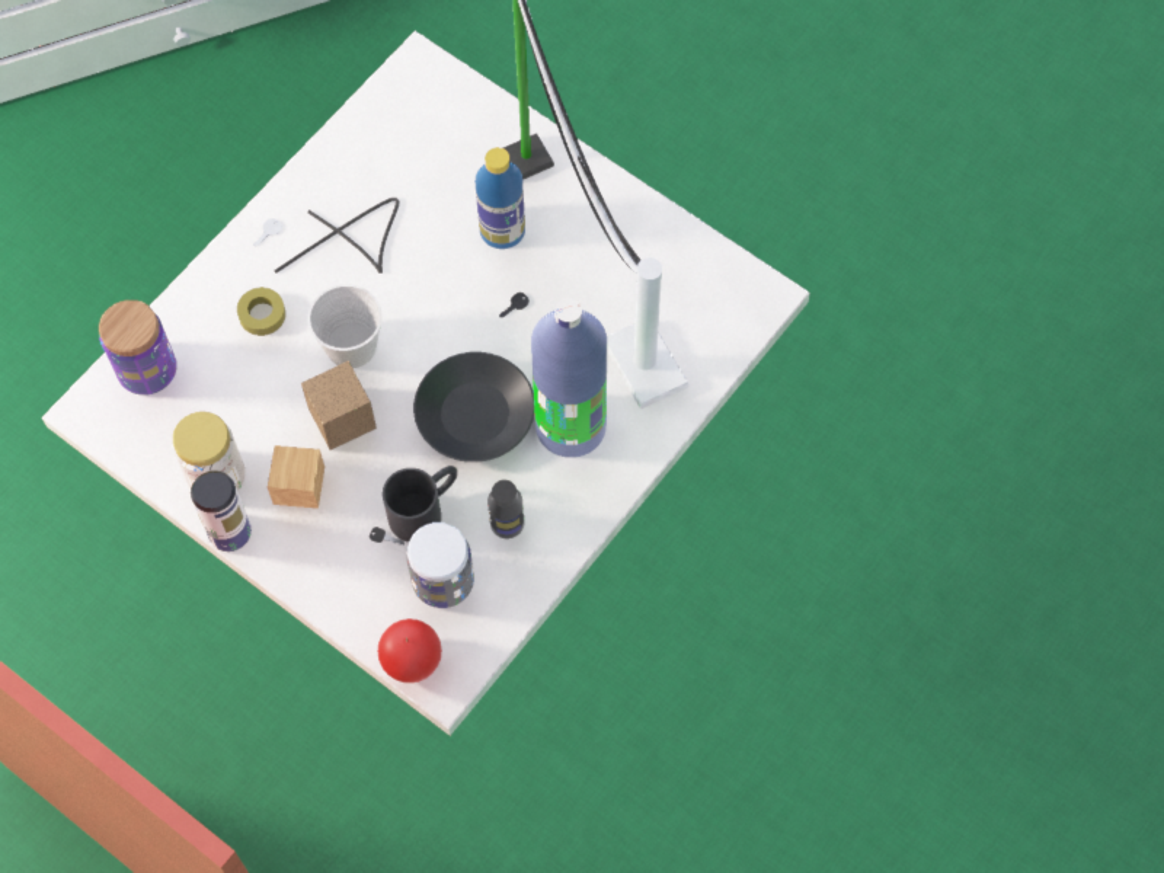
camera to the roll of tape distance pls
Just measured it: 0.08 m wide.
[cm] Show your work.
True size ≈ 8.0 cm (given)
Edges: (238, 318), (282, 304)
Size in the image = √((282 - 238)² + (318 - 304)²) = 46 px
Focal length ≈ 2160 px
Distance from the camera = focal length · true size / size in the image = 2160 · 8.0 / 46 = 375.7 cm
